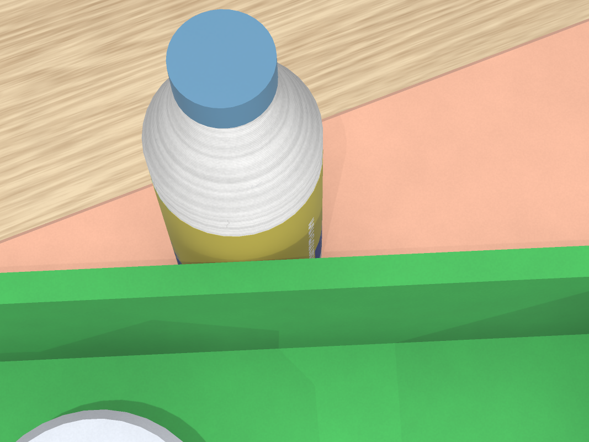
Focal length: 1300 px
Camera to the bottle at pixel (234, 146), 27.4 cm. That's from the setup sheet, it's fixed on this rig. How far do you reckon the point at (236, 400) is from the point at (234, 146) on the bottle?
10.6 cm
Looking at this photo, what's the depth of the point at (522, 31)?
101.6 cm
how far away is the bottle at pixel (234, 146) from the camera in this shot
27.4 cm
